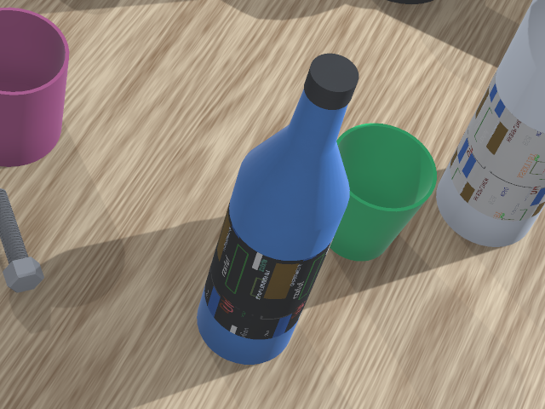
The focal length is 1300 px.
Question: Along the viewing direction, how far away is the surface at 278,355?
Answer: Approx. 100.3 cm

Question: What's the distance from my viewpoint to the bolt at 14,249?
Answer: Approx. 98.9 cm

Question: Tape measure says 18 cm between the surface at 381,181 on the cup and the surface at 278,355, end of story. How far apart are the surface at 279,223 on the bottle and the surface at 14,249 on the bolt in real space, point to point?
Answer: Approx. 25.6 cm

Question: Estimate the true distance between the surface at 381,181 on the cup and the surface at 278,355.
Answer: 18 cm

